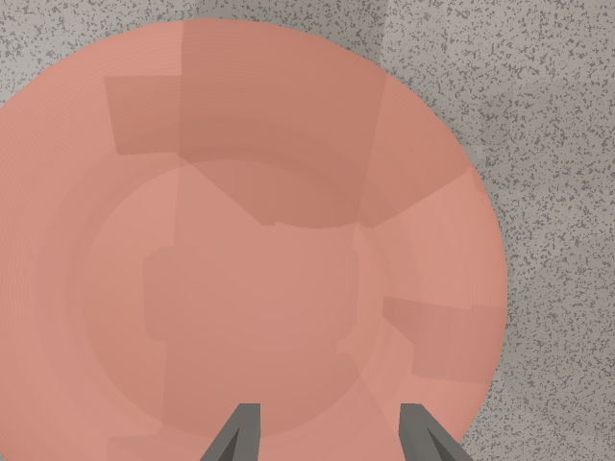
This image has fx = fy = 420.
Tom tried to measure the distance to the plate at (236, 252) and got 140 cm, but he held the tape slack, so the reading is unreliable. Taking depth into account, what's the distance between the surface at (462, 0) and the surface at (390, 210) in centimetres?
7.8
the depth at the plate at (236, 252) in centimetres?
16
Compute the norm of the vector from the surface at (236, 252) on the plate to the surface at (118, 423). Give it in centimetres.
8.6
